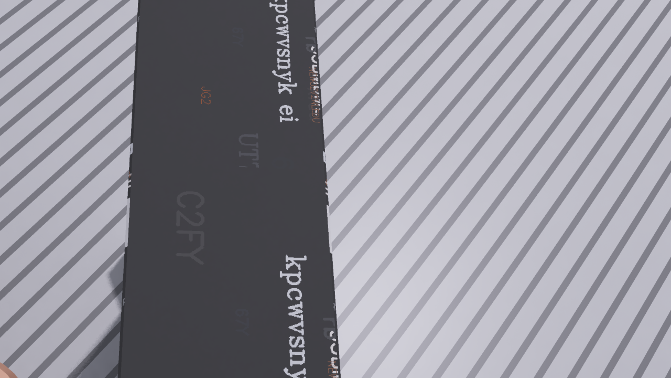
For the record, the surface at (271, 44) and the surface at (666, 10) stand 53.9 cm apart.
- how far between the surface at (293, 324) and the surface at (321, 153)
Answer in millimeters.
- ~58 millimetres
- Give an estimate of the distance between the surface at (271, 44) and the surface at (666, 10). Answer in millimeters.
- 539 millimetres
